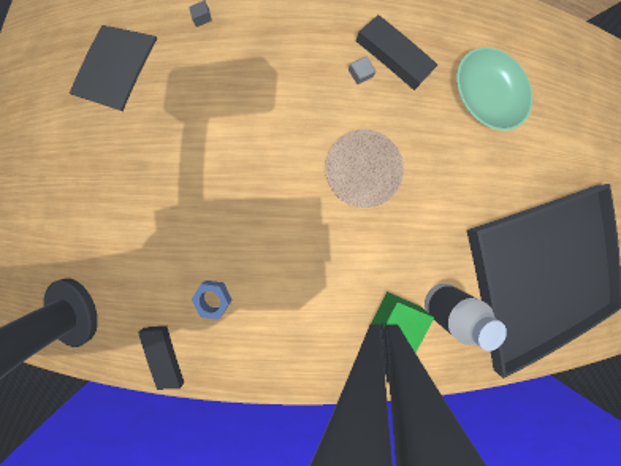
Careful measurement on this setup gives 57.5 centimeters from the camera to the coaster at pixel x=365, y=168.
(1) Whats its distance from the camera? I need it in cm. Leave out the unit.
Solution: 57.5
